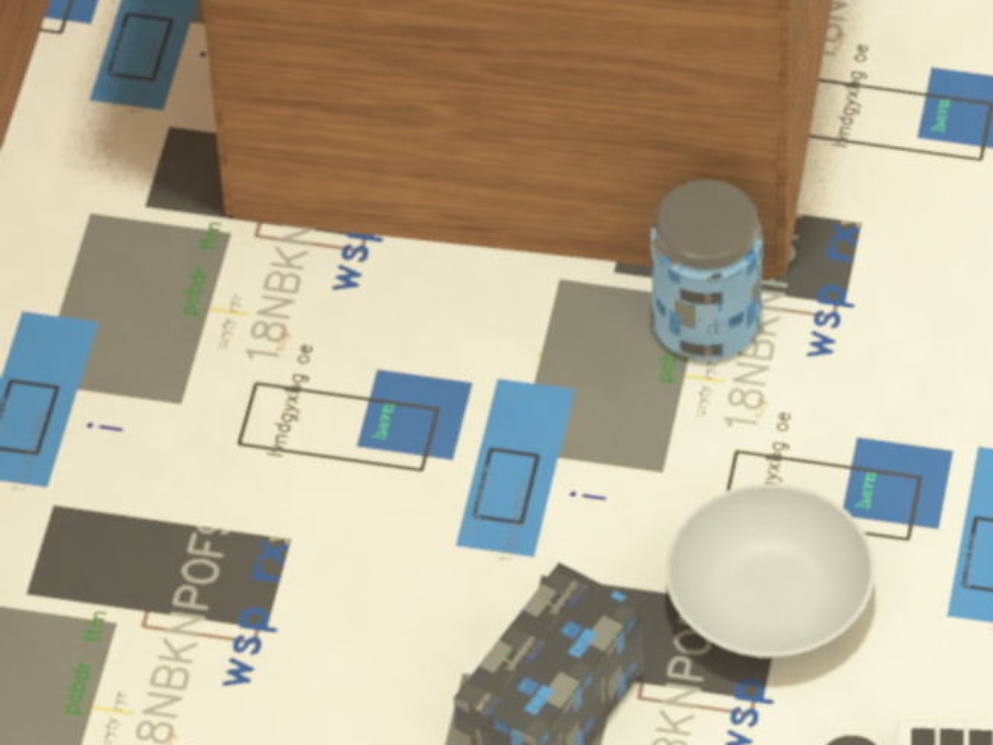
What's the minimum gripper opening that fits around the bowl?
About 0.5 feet

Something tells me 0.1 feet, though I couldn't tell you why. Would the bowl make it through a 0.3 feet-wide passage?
No

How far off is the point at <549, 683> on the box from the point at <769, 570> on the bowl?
About 0.7 feet

